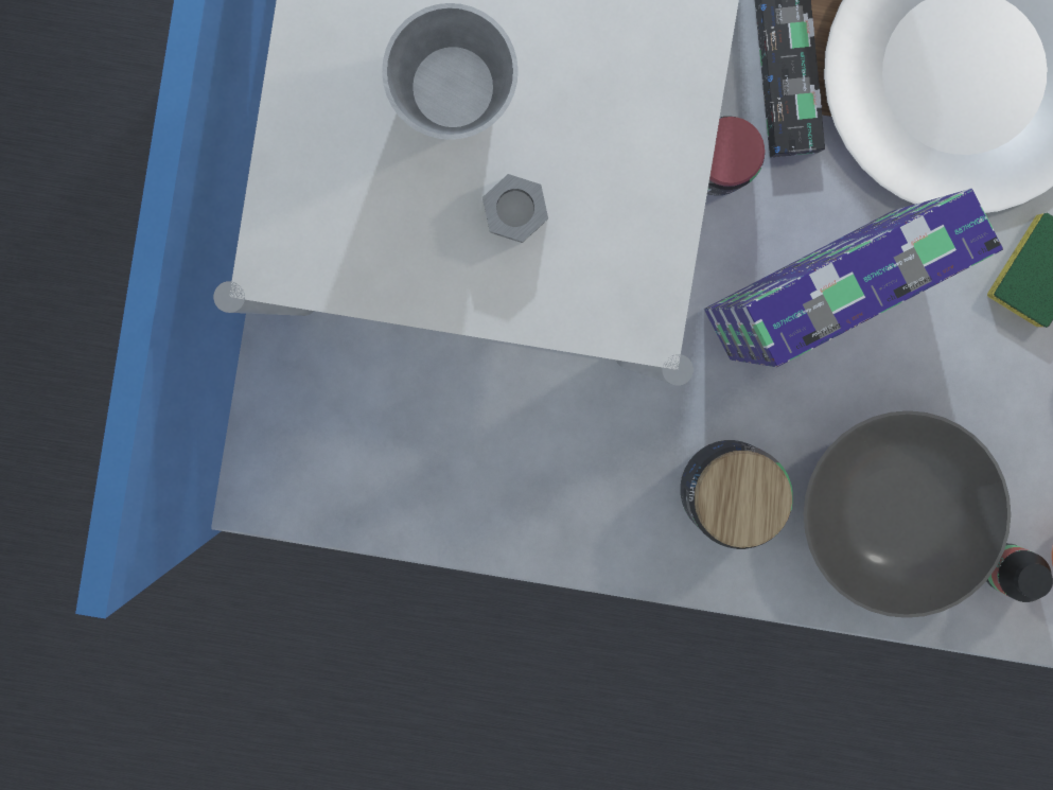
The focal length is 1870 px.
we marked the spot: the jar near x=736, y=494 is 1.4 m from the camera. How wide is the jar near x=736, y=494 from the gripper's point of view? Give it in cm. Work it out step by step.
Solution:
Distance from the camera = 140.0 cm, as given
Edges: (687, 465), (784, 523)
Size in pixels = sqrt((784 - 687)^2 + (523 - 465)^2) = 113 px
Actual size = distance from the camera * size in pixels / focal length = 140.0 * 113 / 1870 = 8.5 cm
